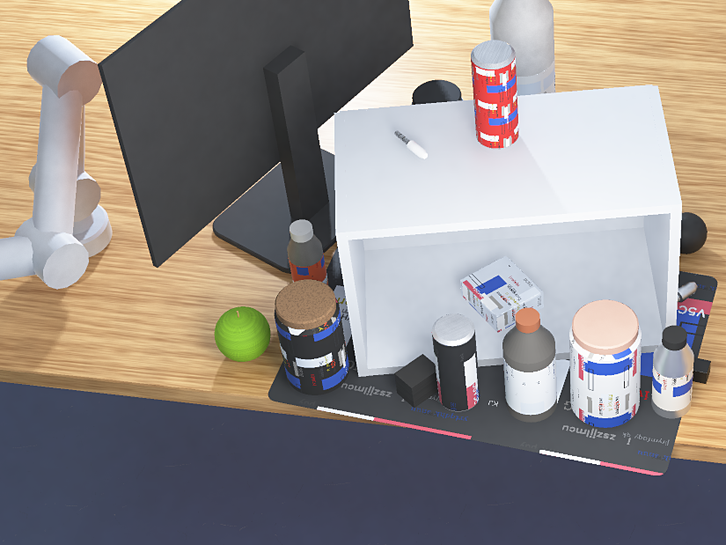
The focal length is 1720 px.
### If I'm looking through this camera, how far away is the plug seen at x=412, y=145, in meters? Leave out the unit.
2.13

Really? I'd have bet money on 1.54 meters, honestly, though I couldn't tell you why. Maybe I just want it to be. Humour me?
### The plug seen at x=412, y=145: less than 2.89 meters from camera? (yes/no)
Yes.

